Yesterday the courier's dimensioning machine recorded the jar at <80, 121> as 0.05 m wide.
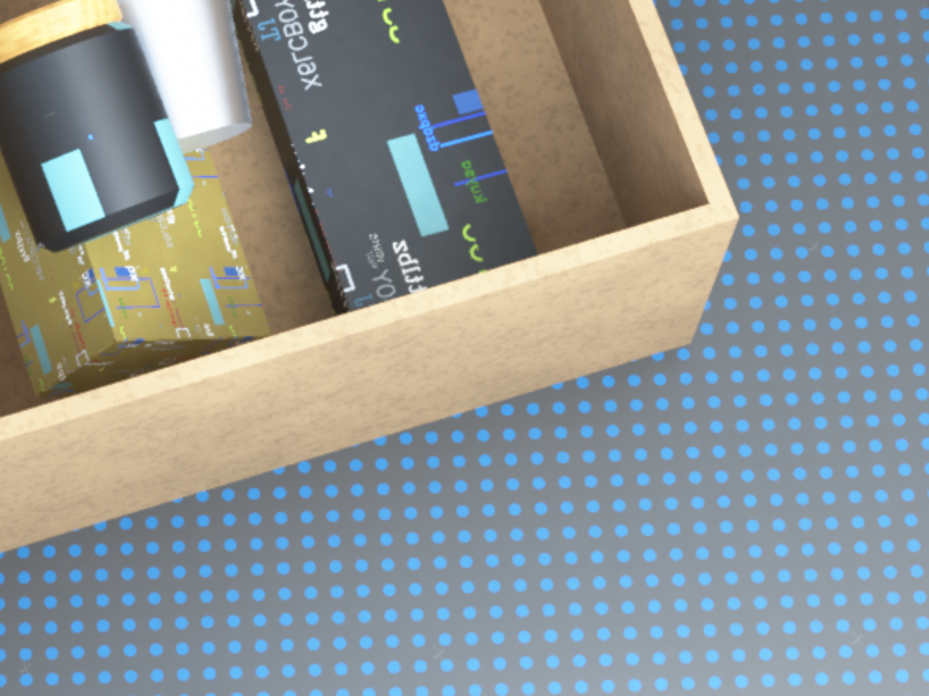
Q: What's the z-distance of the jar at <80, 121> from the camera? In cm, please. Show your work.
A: Physical span ≈ 5.0 cm (from the question)
Endpoints: (1, 149), (158, 89)
Span in pixels = √((158 - 1)² + (149 - 89)²) = 168 px
Focal length ≈ 3420 px
Distance from the camera = focal length × physical span / span in pixels = 3420 × 5.0 / 168 = 101.8 cm
